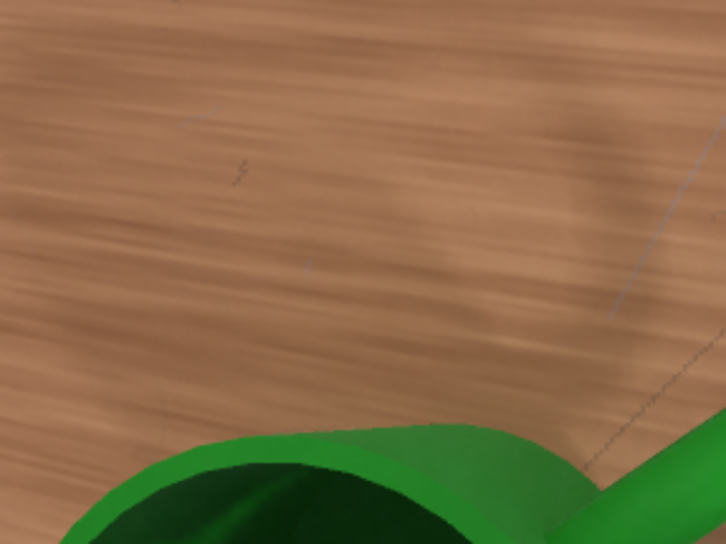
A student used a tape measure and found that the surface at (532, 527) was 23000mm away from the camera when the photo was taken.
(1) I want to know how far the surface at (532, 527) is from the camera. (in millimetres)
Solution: Roughly 129mm. The 23000mm figure must have the wrong number or unit.
